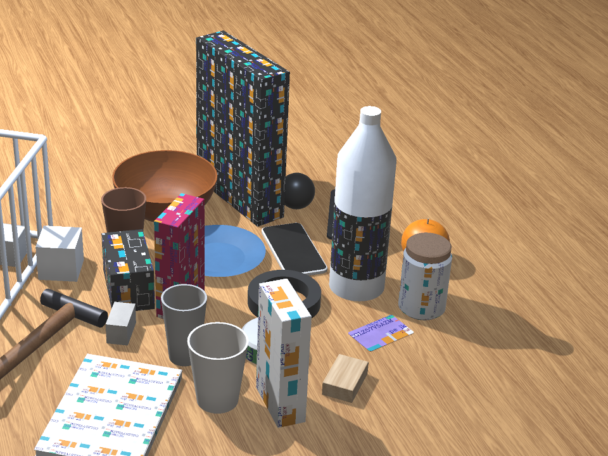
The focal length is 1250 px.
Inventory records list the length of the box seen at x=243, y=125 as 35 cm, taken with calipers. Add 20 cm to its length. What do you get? 55 cm.
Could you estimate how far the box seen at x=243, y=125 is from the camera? 245 cm.
